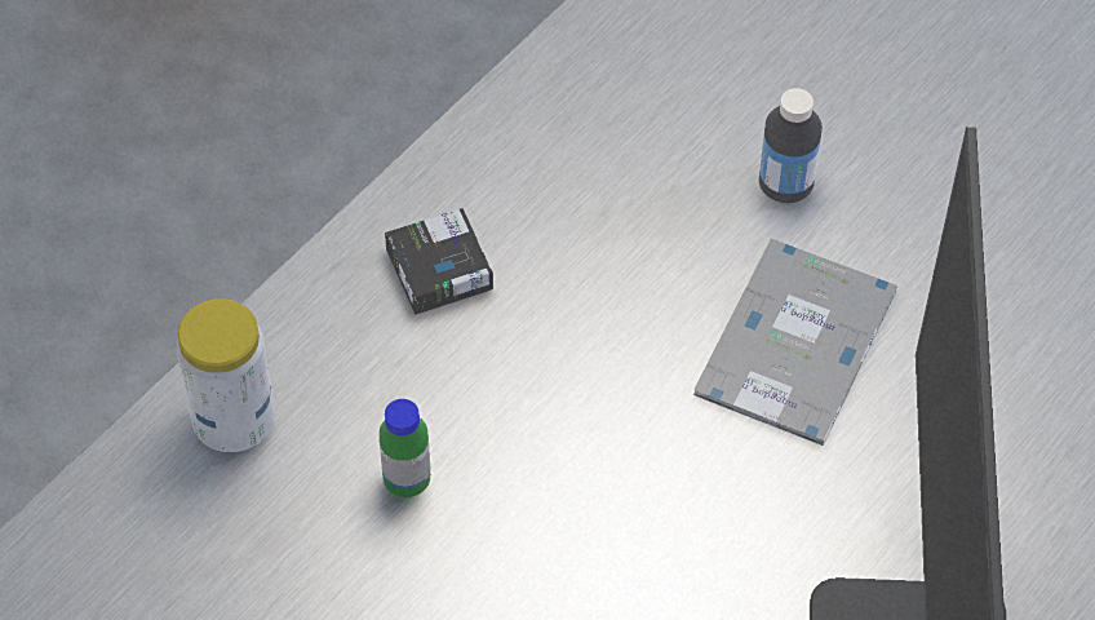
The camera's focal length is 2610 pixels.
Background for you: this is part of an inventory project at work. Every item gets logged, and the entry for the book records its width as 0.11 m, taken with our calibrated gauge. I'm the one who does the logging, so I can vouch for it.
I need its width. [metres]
0.11

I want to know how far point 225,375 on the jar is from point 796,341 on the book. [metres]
0.46

